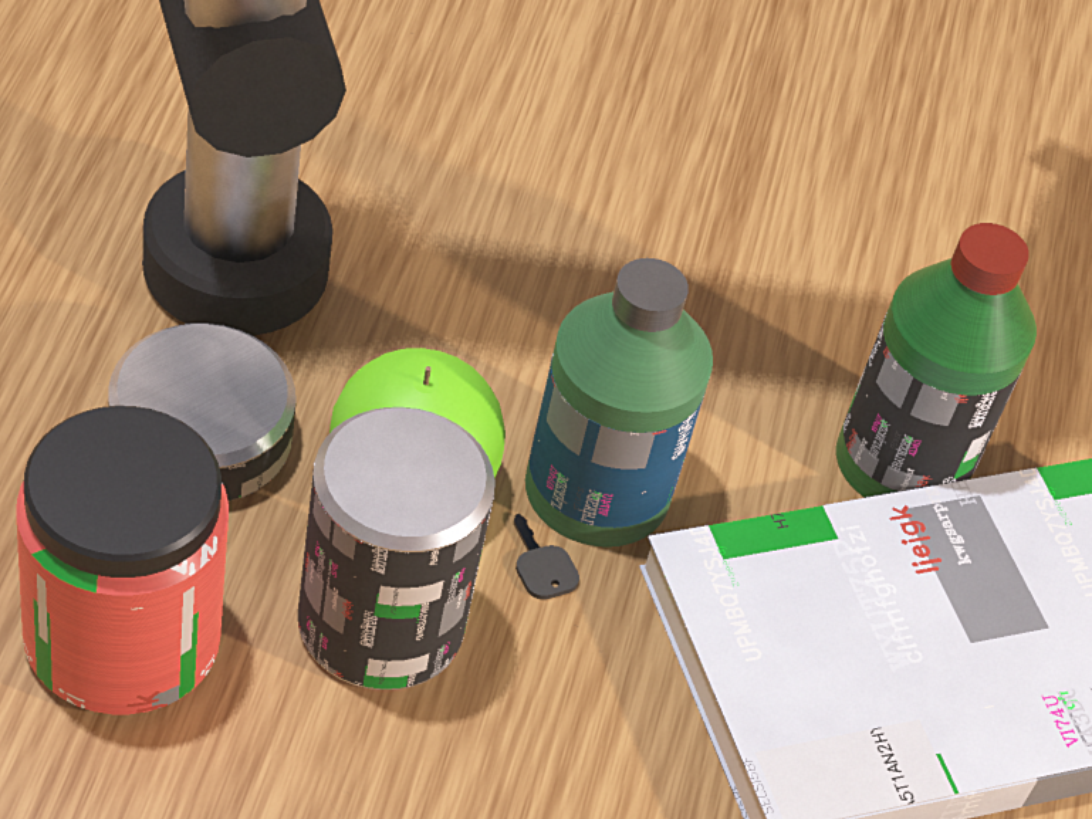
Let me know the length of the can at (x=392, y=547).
Around 12.6 cm long.
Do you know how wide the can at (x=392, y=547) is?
The can at (x=392, y=547): about 7.2 cm.
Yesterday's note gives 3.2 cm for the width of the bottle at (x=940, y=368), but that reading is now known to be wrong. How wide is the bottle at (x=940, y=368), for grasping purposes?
Something like 6.4 cm.
